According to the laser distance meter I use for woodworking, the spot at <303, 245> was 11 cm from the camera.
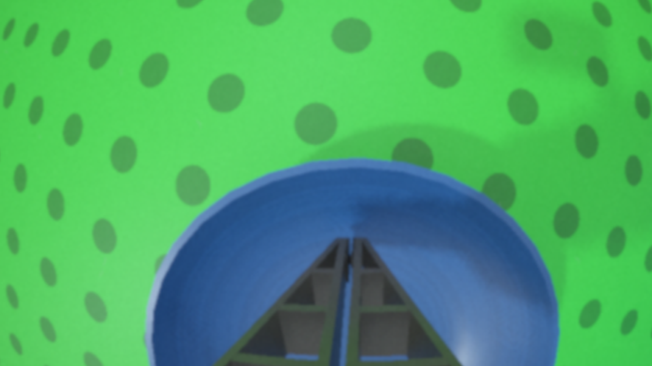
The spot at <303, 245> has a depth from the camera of 11 cm.
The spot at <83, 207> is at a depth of 12.3 cm.
